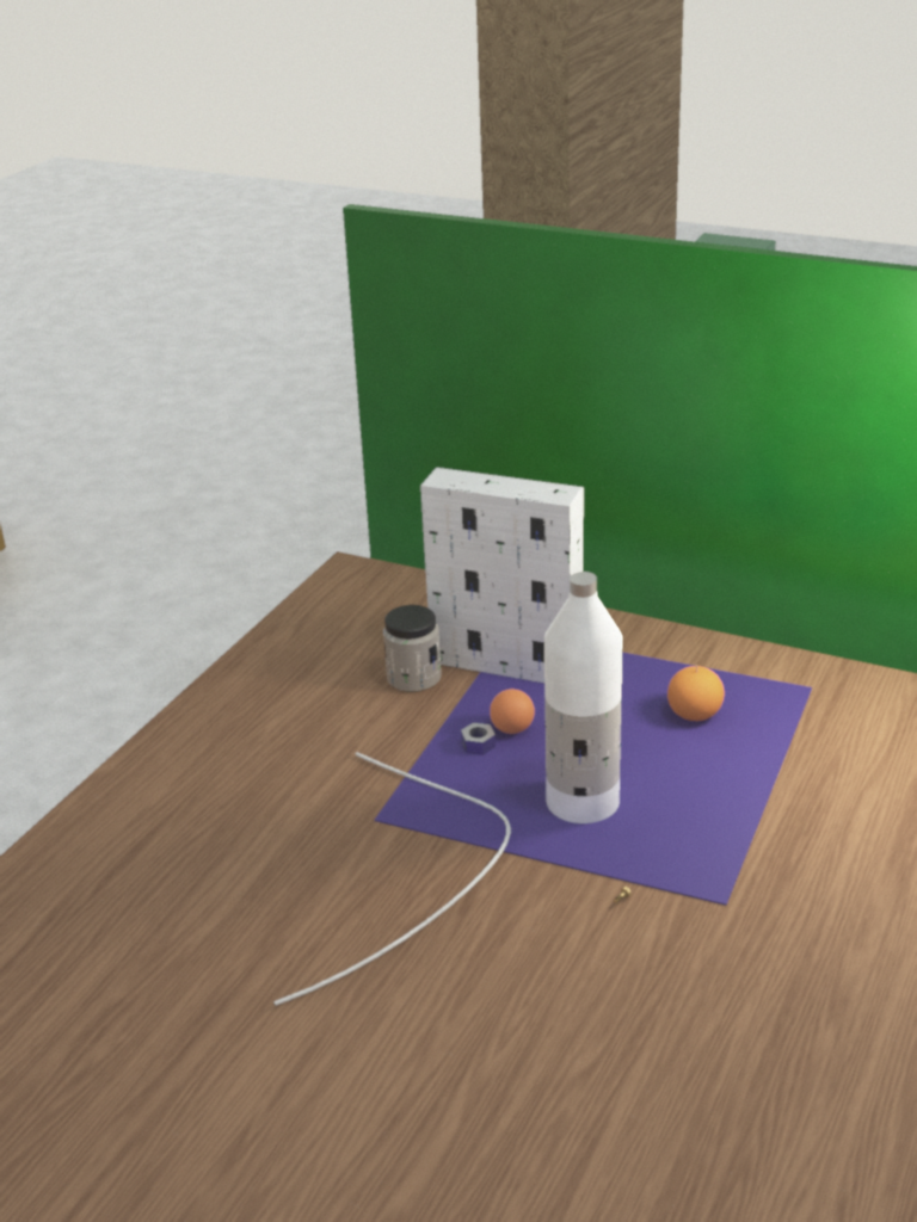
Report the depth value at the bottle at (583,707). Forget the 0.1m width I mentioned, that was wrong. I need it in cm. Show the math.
Physical size: about 8.6 cm
Edges: (545, 697), (620, 697)
Apparent size = 620 - 545 = 75 px
Focal length: about 1560 px
Distance = focal length * physical size / apparent size = 1560 * 8.6 / 75 = 178.9 cm
